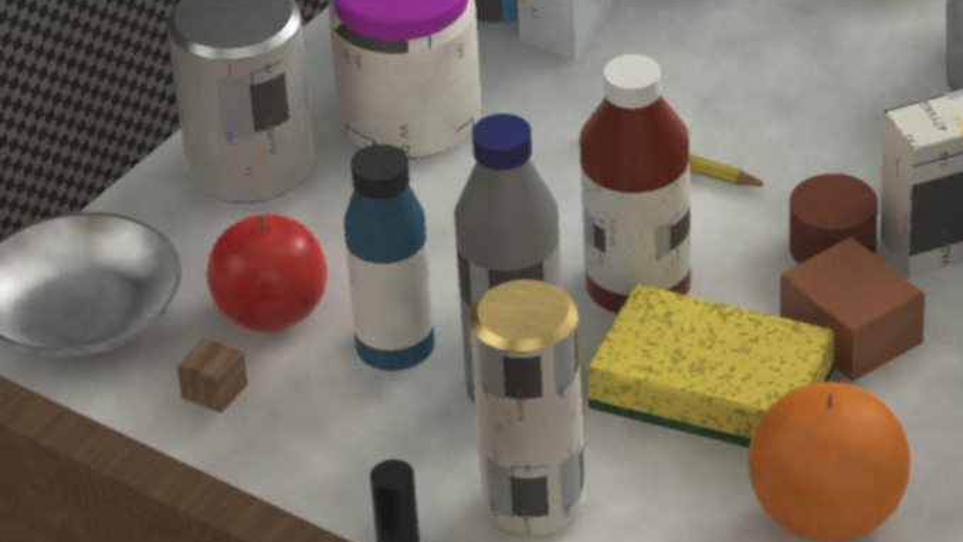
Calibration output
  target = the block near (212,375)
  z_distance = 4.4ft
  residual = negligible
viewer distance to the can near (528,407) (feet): 4.1
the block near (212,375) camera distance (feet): 4.4
